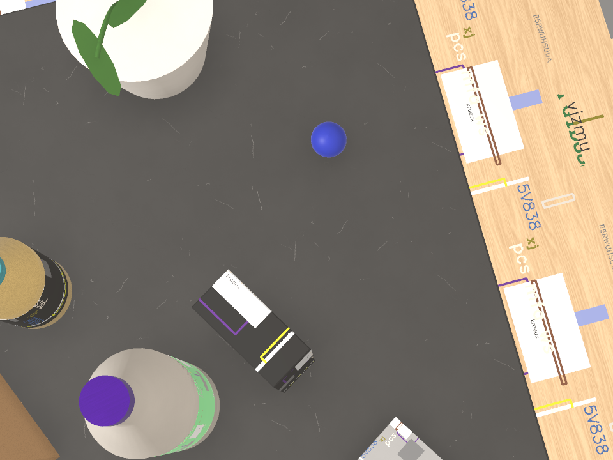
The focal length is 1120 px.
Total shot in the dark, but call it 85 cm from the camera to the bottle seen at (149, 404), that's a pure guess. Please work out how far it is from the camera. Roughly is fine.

around 73 cm

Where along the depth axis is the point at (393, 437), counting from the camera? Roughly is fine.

around 94 cm

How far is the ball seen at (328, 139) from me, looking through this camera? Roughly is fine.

around 96 cm

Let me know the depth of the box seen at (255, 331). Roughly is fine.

around 80 cm

